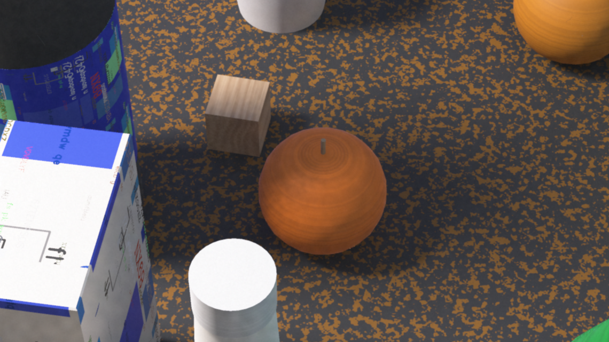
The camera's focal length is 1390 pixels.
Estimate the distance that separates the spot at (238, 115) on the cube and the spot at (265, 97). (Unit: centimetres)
2 centimeters

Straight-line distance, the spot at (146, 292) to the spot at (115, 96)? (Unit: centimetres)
10 centimeters

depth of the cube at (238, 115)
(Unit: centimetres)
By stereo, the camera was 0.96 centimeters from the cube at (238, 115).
That 0.96 centimeters doesn't fit this picture. I'd estimate 78.8 centimeters.

